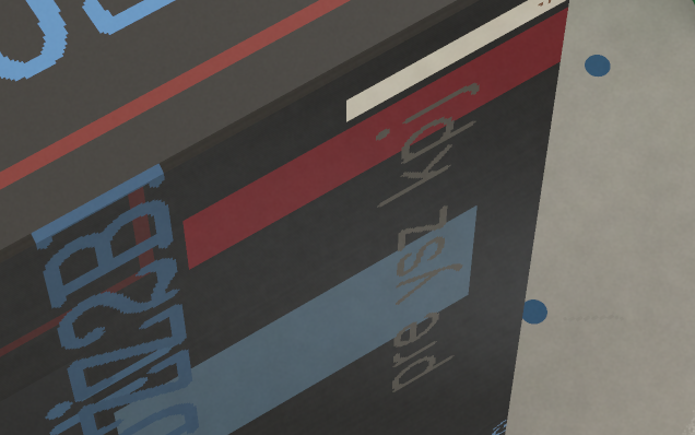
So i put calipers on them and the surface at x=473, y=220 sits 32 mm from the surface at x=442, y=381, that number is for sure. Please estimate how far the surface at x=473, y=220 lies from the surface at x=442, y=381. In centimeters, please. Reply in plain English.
Straight-line distance, the surface at x=473, y=220 to the surface at x=442, y=381: 3.2 centimetres.
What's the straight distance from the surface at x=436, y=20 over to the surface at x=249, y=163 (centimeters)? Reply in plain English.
As the crow flies, the surface at x=436, y=20 to the surface at x=249, y=163 is 1.7 centimetres.
